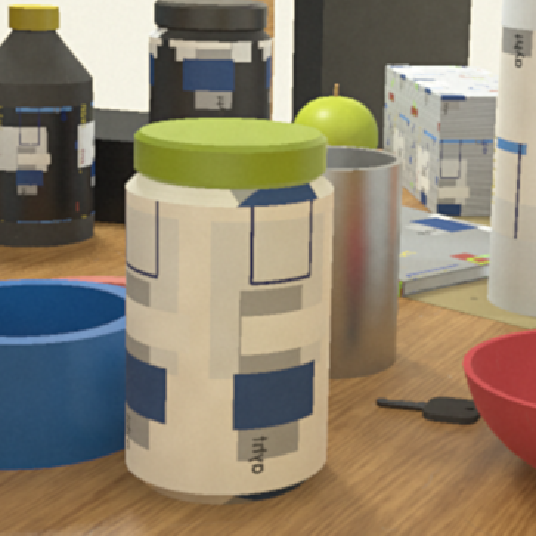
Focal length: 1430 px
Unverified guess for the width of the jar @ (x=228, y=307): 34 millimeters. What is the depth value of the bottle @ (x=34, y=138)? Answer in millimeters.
~847 millimeters
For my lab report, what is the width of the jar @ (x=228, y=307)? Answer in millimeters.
~71 millimeters
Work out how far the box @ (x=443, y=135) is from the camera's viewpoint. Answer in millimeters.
~983 millimeters
